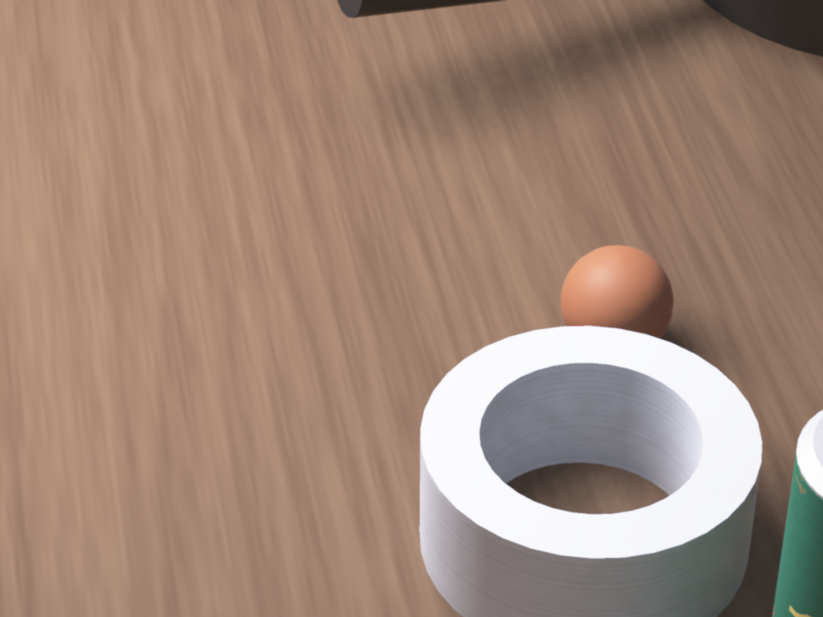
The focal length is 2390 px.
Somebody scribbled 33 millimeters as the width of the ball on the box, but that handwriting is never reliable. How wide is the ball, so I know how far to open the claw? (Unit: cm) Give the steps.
Depth ≈ 89.5 cm
Edges: (564, 281), (673, 296)
Size in pixels = √((673 − 564)² + (296 − 281)²) = 110 px
Physical size = depth × size in pixels ÷ focal length = 89.5 × 110 ÷ 2390 = 4.1 cm
